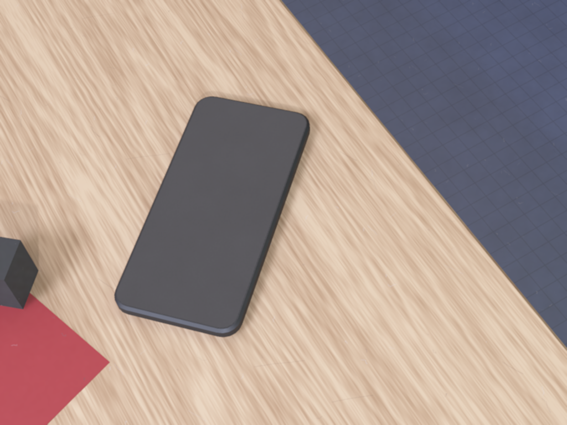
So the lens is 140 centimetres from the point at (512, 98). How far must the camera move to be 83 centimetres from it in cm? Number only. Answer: 57
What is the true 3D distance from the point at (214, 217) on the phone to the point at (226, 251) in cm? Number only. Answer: 2
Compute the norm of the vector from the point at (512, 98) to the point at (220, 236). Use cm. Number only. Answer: 100.1
